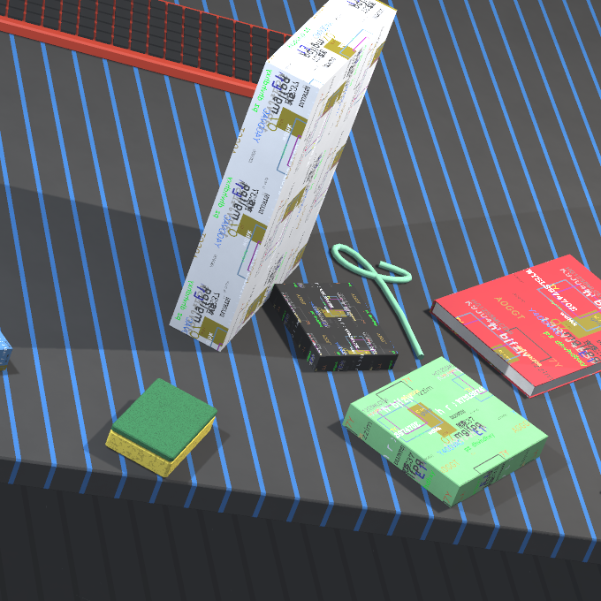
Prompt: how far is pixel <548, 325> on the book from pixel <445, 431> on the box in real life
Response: 0.9 feet

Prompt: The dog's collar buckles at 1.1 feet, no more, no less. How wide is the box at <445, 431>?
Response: 0.5 feet

